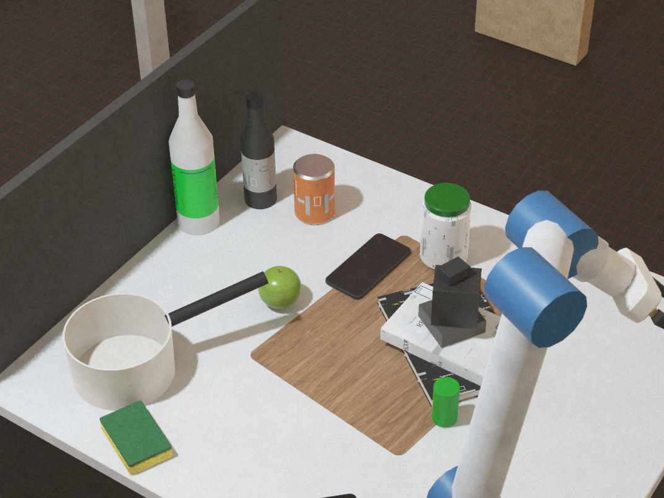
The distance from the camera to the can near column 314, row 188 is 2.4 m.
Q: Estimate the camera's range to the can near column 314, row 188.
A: 2.4 m.
